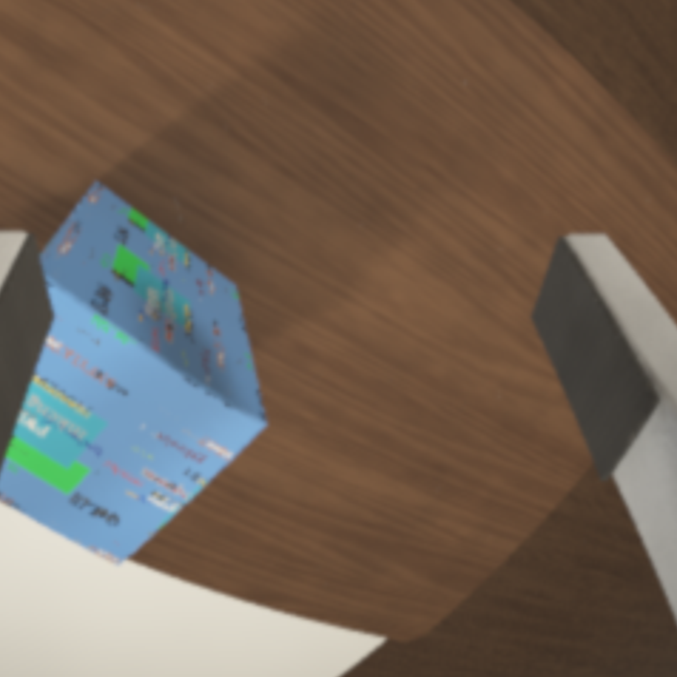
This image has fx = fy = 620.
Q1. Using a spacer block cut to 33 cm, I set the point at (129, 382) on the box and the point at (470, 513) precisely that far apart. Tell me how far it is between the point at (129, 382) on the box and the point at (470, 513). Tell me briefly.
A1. Straight-line distance, the point at (129, 382) on the box to the point at (470, 513): 33 cm.

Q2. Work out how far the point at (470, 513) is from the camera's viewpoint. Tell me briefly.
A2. The point at (470, 513) has a depth from the camera of 45 cm.

